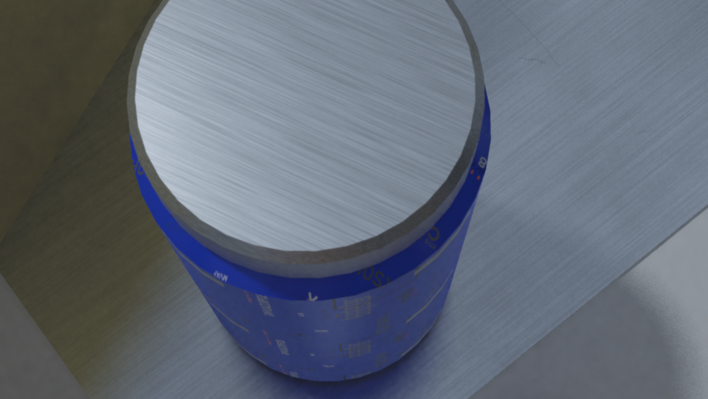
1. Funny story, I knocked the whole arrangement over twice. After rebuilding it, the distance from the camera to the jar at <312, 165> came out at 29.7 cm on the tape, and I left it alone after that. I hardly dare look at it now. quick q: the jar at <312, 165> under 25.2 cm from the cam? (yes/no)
no
